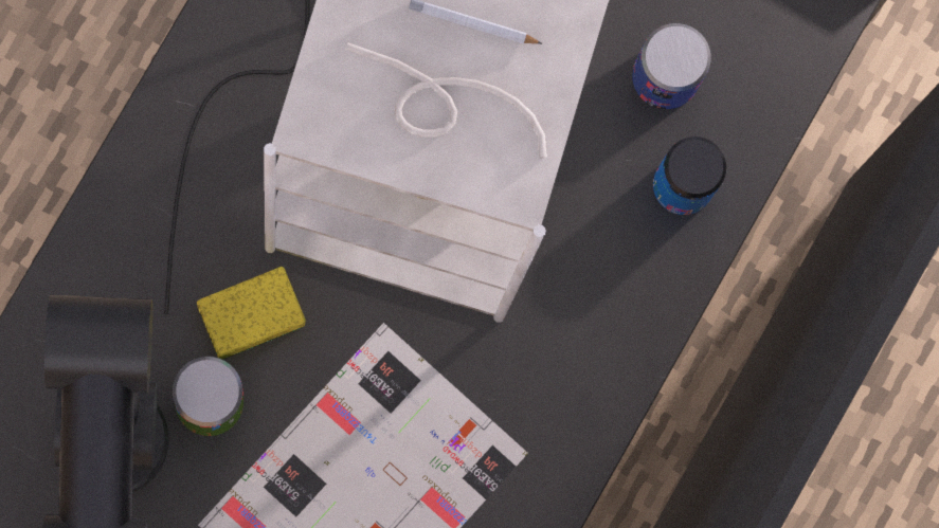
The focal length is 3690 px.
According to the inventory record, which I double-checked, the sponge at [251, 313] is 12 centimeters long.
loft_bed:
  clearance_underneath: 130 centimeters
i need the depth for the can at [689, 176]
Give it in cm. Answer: around 467 centimeters
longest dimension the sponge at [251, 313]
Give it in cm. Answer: 12 centimeters
